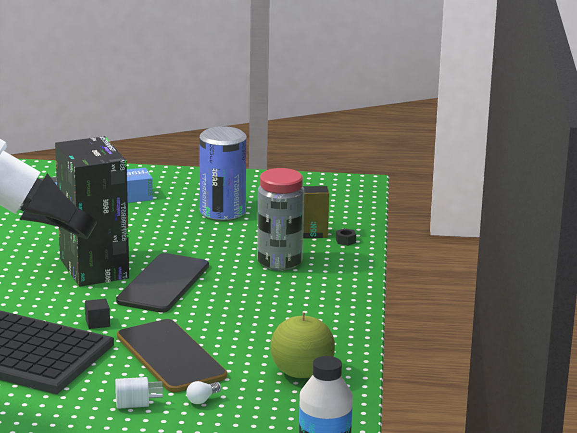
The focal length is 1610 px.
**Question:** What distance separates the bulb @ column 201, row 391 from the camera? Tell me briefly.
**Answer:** It's roughly 1.82 m from the lens.

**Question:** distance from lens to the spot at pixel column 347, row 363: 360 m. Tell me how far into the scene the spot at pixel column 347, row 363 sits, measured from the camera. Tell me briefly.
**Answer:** About 1.92 m, going by the photo. Is 360 m a typo?

